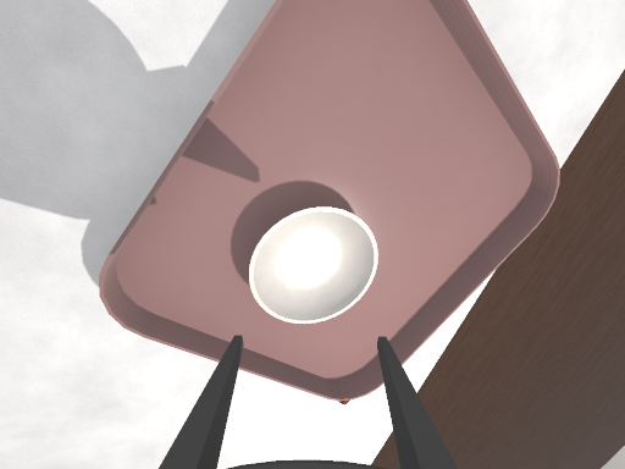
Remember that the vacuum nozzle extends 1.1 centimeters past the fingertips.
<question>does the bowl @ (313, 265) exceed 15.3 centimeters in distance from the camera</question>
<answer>yep</answer>
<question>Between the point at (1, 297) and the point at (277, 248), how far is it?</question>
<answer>16.5 centimeters</answer>
